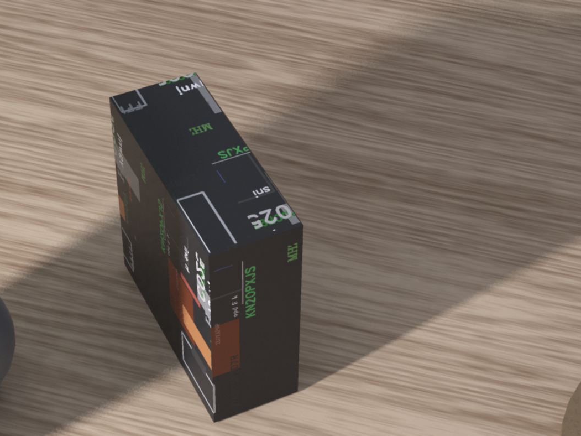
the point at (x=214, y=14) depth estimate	23 inches
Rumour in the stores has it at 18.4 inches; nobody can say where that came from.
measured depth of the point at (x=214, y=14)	23 inches
